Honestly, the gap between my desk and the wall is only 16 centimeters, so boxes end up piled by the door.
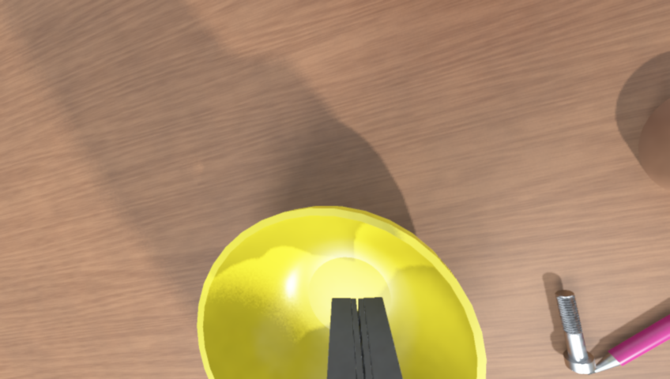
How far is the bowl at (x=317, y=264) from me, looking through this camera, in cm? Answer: 18.3
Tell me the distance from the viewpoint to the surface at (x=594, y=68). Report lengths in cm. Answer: 14.4
